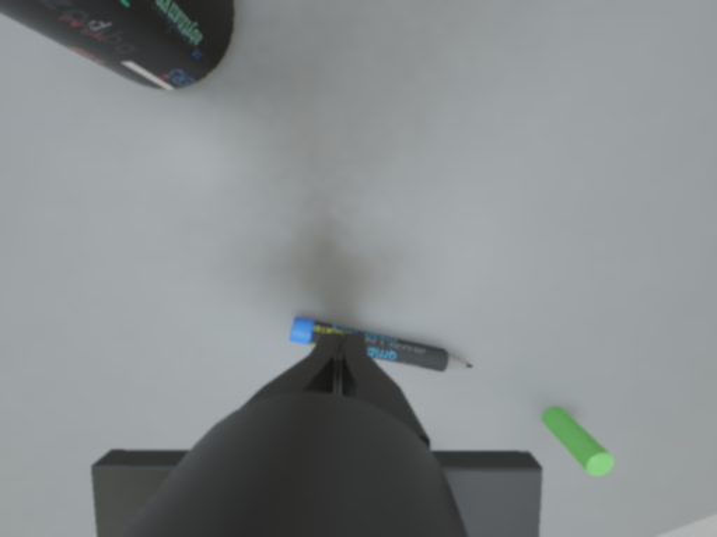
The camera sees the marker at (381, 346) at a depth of 0.18 metres.
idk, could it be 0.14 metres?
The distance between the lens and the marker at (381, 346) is 0.18 metres.
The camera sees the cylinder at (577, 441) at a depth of 0.2 metres.
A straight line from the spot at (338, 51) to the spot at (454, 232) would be 0.12 metres long.
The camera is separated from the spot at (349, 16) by 0.14 metres.
